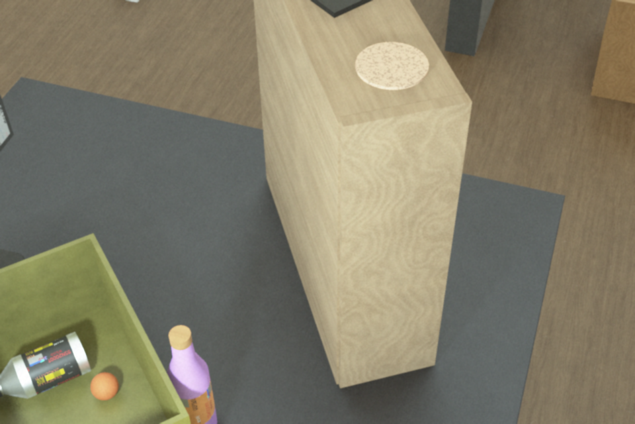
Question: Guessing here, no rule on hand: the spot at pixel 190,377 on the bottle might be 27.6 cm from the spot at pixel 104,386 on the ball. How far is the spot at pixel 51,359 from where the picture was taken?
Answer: 142.5 cm

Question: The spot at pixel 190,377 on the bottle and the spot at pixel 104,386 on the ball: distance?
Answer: 20 cm

